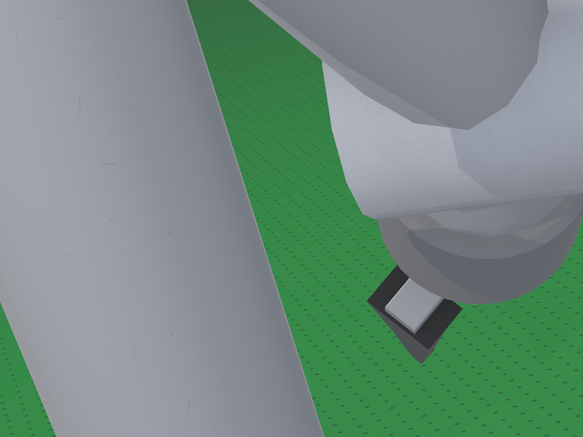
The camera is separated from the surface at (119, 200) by 38 centimeters.
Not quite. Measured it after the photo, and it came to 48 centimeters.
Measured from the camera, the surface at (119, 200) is 48 centimeters away.
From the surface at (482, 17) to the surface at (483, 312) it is 92 centimeters.
